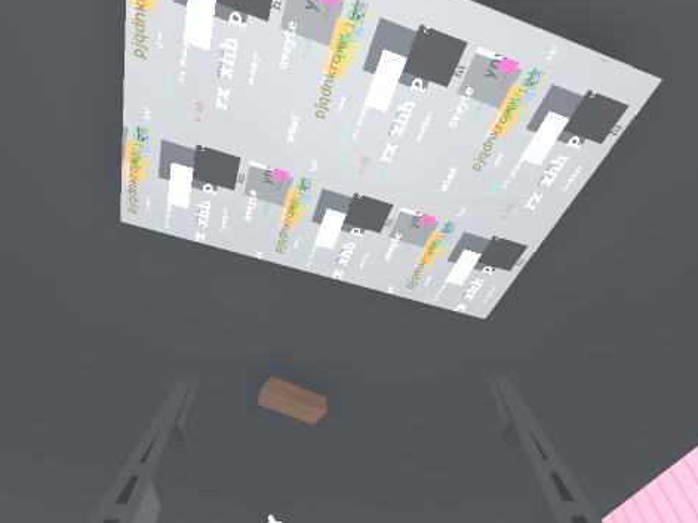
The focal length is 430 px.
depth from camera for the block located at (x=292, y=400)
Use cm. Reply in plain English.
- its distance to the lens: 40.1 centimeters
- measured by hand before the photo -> Measured from the camera, the block located at (x=292, y=400) is 40.1 centimetres away.
